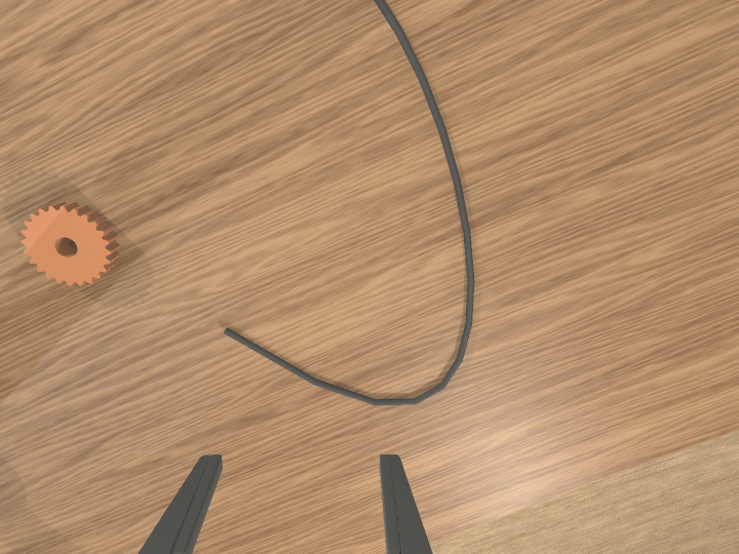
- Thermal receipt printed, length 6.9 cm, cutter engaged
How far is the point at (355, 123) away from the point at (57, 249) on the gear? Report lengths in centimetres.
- About 19.6 cm.
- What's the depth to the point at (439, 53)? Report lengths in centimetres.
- It's roughly 25.5 cm from the lens.
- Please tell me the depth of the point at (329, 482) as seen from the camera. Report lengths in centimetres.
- Somewhere near 37.3 cm.
